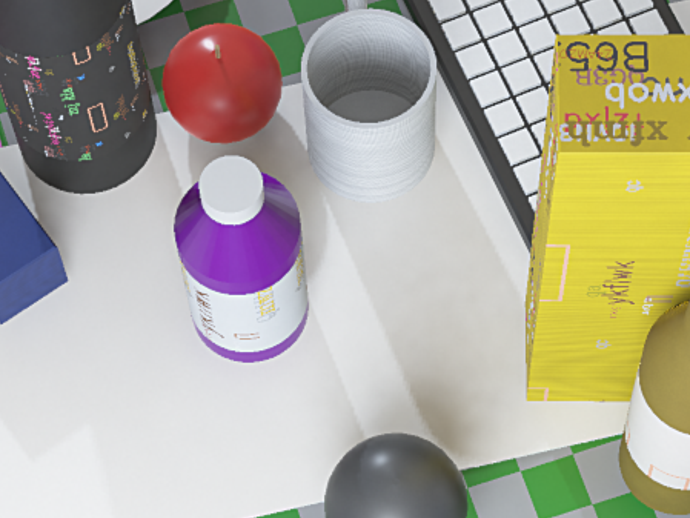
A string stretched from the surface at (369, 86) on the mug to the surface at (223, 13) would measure 9.7 centimeters.
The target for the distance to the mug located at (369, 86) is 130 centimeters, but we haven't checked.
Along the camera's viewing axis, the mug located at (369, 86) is 130.3 centimeters out.
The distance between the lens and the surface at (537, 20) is 131.1 centimeters.
